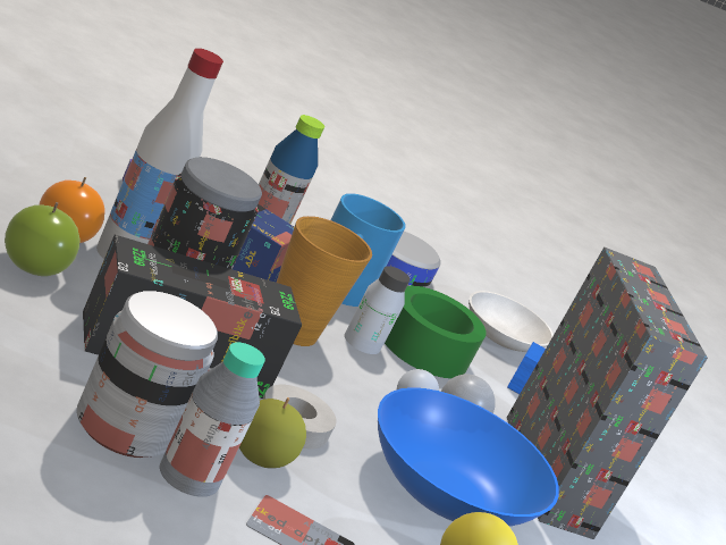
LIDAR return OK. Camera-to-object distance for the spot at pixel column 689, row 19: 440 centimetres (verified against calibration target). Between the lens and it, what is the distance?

440 centimetres.

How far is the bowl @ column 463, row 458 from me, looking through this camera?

139.6 centimetres.

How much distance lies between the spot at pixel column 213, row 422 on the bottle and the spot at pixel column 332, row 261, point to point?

31.9 centimetres.

